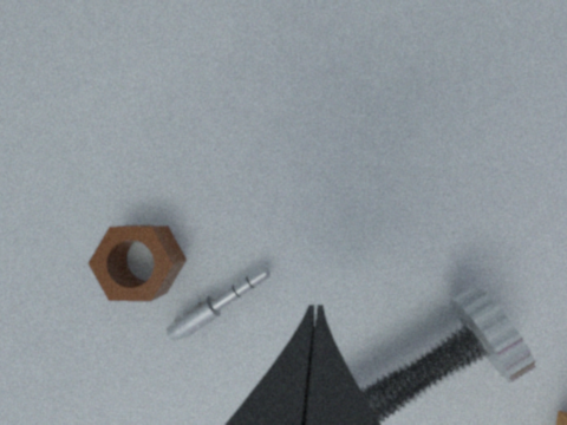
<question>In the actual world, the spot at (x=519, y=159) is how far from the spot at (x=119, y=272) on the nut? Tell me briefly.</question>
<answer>approx 190 millimeters</answer>
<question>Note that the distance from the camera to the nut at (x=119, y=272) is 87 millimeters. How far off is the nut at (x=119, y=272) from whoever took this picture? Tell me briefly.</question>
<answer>It's 87 millimeters.</answer>
